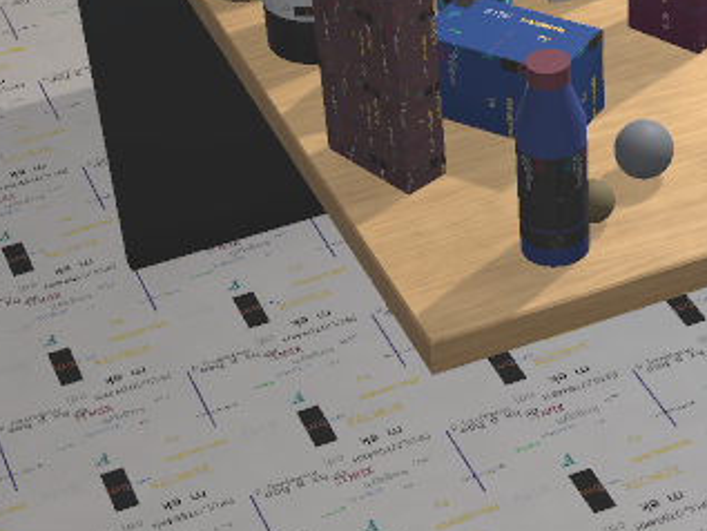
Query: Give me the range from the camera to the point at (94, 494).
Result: about 2.32 meters
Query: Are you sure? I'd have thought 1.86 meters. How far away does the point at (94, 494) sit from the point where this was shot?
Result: about 2.32 meters
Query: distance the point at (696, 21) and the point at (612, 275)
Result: about 0.28 meters
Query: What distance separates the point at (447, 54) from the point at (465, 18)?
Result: about 0.04 meters
